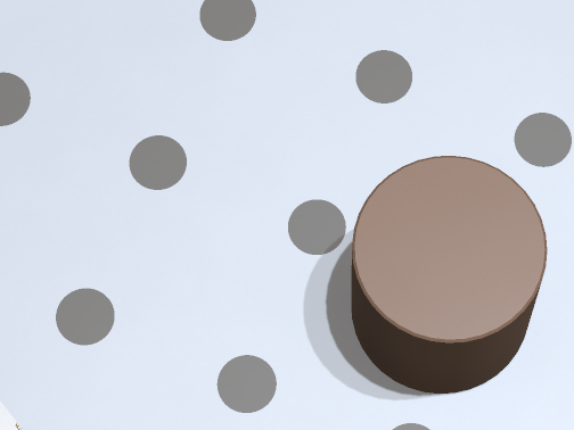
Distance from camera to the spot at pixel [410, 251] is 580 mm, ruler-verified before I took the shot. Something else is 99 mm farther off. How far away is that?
679 mm
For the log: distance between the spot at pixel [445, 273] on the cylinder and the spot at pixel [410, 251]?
Around 10 mm
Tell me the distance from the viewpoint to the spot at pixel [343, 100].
Around 653 mm
